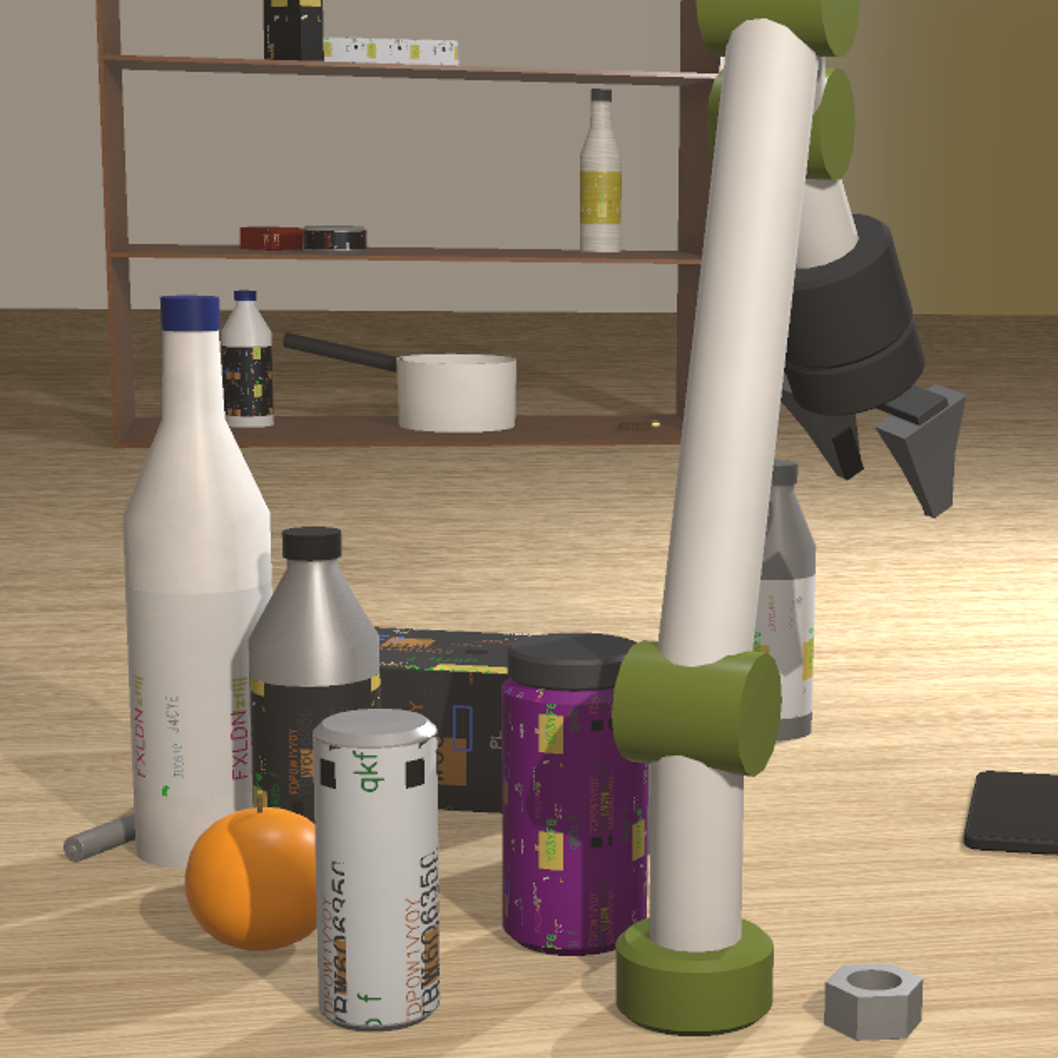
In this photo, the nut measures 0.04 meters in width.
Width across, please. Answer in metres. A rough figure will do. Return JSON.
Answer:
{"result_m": 0.04}
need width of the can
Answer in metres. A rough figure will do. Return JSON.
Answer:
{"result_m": 0.05}
